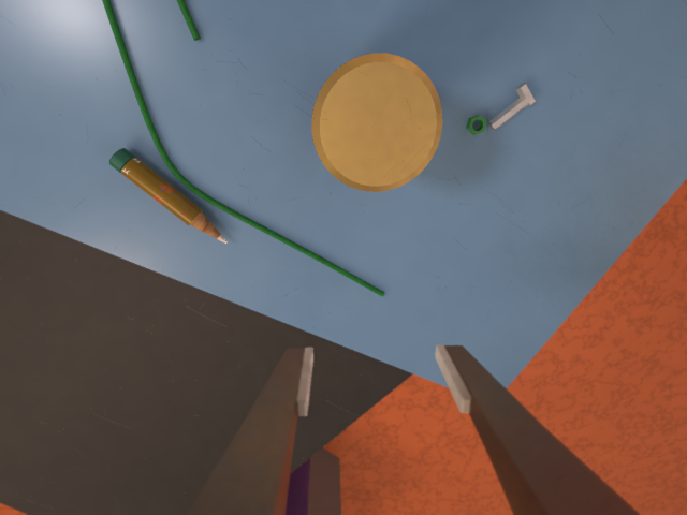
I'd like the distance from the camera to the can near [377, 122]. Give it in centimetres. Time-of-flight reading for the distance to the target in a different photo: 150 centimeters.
18.4 centimeters from the camera.
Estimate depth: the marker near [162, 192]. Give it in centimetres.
It's about 29.9 centimeters away.
